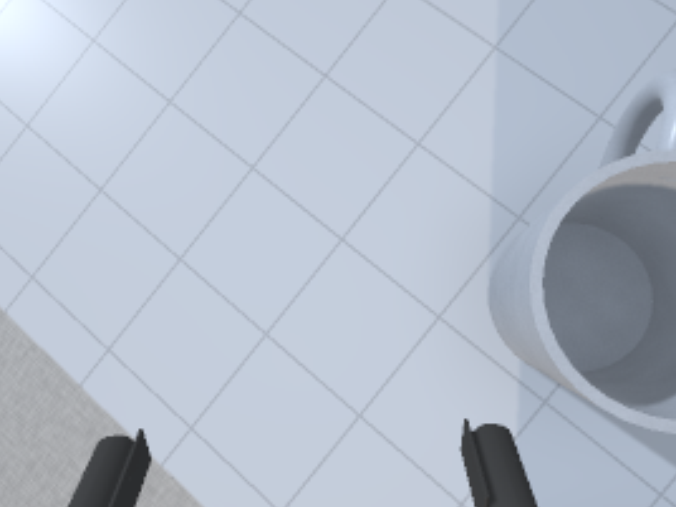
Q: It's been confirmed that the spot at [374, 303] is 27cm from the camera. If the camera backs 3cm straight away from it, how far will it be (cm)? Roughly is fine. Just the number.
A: 30
